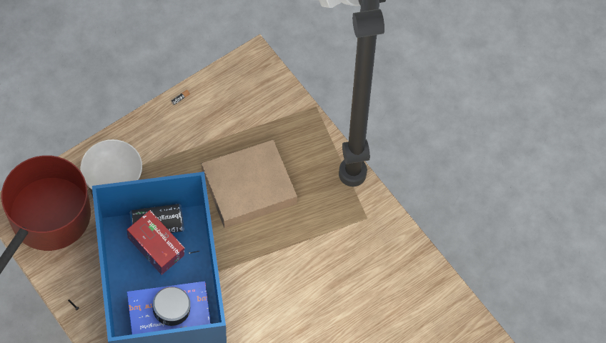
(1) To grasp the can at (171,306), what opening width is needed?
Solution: 0.3 ft
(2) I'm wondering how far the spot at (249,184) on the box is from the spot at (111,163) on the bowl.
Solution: 1.1 ft
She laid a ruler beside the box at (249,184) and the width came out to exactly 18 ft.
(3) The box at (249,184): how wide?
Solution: About 0.6 ft, going by the photo. Is 18 ft a typo?
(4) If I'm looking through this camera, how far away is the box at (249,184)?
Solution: 11.3 ft
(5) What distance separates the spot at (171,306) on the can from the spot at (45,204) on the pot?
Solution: 1.5 ft
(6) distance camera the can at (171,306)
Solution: 10.5 ft
